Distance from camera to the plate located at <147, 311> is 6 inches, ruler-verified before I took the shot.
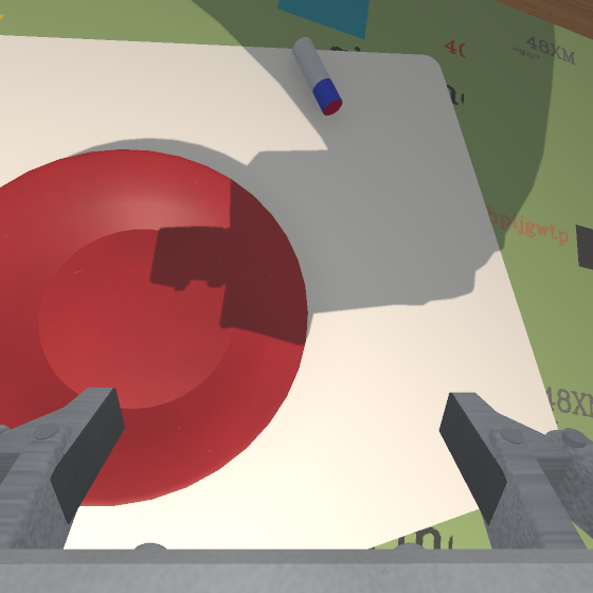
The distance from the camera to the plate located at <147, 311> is 6 inches.
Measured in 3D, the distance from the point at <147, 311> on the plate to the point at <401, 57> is 9 inches.
